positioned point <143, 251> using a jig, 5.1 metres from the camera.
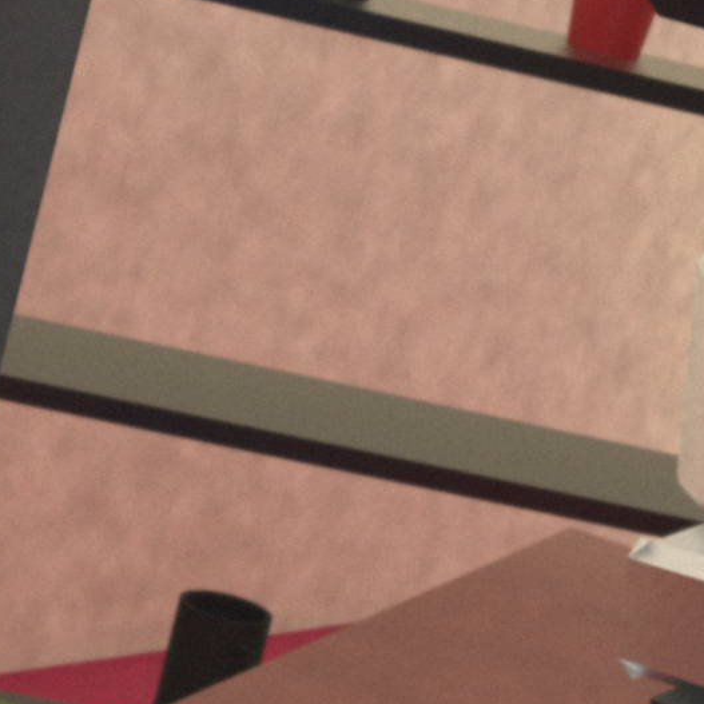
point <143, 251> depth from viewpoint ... 5.1 metres
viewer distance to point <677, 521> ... 2.5 metres
